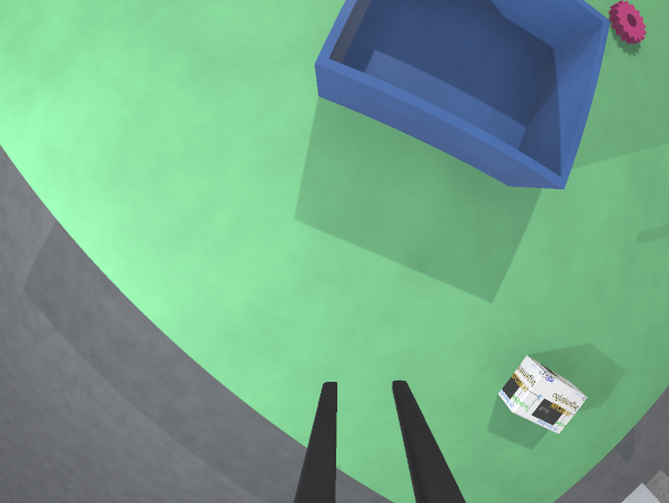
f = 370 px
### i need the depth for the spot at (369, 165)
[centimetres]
The z-distance from the camera to the spot at (369, 165) is 24.1 centimetres.

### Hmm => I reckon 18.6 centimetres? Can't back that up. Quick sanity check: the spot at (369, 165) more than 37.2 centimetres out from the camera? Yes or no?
No.

